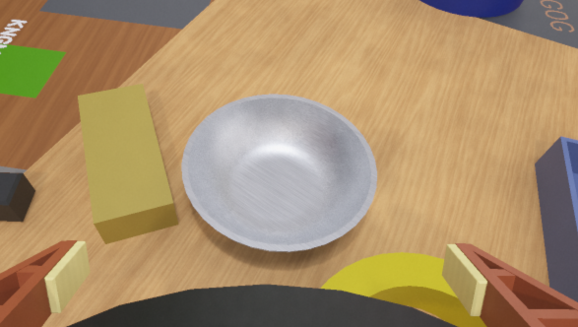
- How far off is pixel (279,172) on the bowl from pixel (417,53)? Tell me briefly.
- Close to 157mm.
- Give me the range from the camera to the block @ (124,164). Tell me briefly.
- Maybe 206mm.
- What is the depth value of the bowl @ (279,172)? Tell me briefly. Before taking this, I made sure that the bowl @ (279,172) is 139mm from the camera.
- Depth: 139mm.
